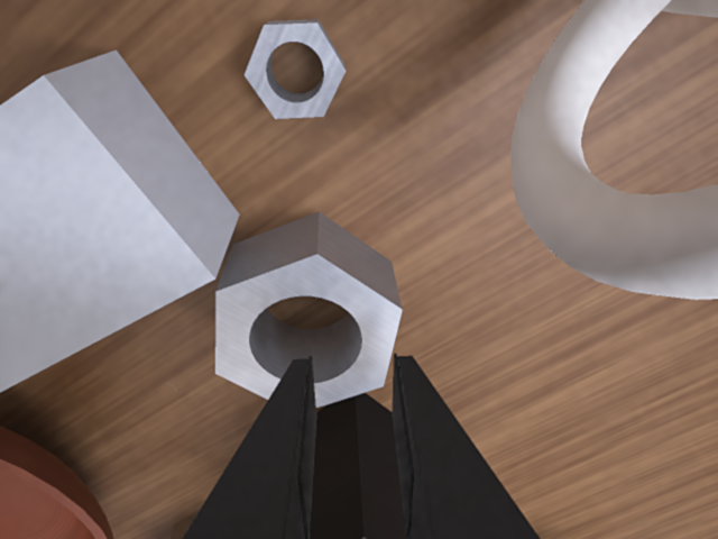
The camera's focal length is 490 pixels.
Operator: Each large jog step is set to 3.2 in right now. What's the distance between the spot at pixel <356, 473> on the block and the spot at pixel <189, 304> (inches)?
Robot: roughly 2.3 in
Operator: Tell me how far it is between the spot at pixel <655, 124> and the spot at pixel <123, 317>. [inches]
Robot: roughly 4.6 in
